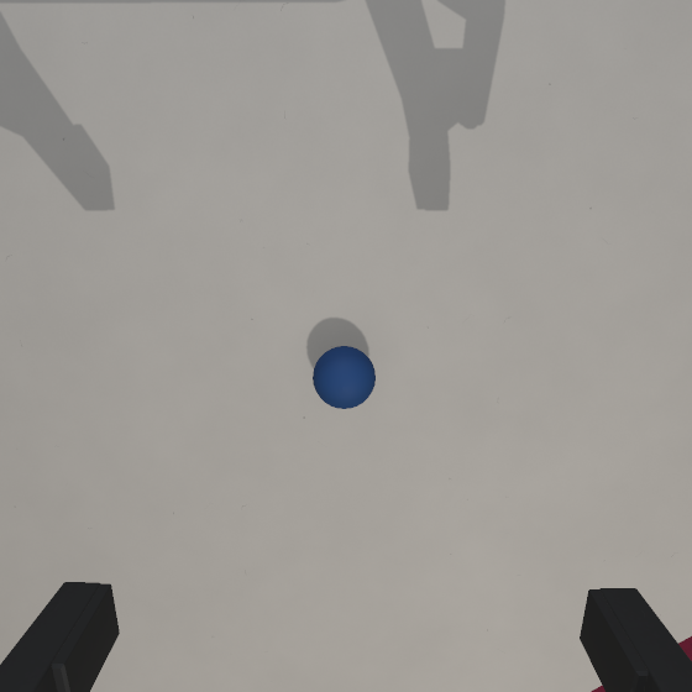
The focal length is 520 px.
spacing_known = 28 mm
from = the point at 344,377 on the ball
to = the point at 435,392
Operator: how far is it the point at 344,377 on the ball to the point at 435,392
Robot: It comes to 28 mm.
